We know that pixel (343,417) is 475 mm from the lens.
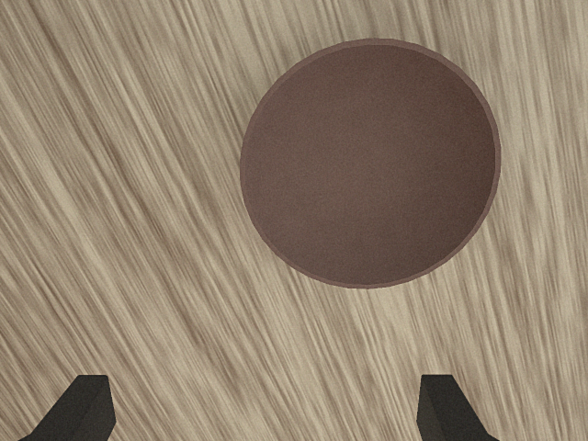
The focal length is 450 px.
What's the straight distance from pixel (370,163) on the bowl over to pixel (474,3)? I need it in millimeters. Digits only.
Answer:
135
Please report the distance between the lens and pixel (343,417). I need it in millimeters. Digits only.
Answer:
475
